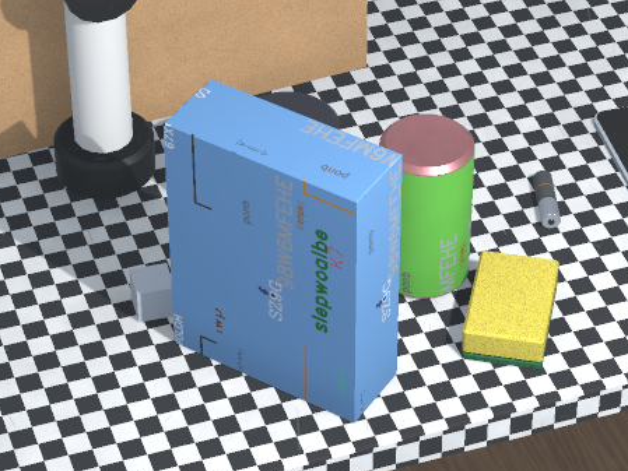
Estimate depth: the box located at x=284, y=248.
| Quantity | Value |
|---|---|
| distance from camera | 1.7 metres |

The camera is 1.7 metres from the box located at x=284, y=248.

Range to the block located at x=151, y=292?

That's 1.83 metres.

